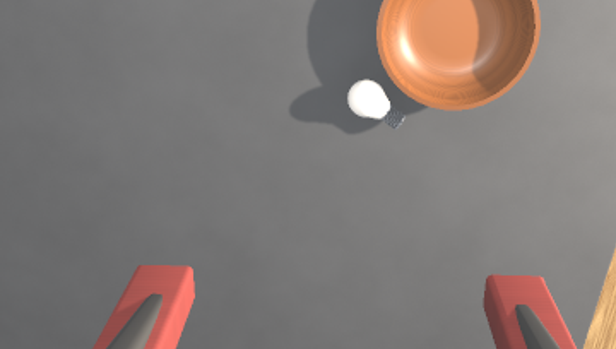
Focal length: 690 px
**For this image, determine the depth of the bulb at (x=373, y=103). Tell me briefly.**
The bulb at (x=373, y=103) has a depth from the camera of 41.3cm.

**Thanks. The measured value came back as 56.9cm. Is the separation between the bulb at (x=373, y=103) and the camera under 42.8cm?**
Nope.

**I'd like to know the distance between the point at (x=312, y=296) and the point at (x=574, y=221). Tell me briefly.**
The vector from the point at (x=312, y=296) to the point at (x=574, y=221) has a length of 25.8cm.

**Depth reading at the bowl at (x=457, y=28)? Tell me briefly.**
The bowl at (x=457, y=28) has a depth from the camera of 56.6cm.

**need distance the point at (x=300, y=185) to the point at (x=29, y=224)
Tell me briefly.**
The distance from the point at (x=300, y=185) to the point at (x=29, y=224) is 26.6cm.

